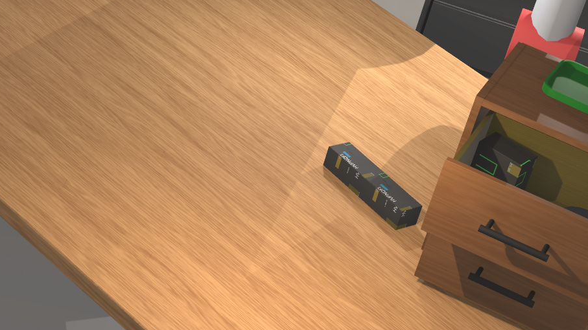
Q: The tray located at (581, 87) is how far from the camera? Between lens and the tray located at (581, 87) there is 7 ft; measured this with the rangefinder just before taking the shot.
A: 7 ft
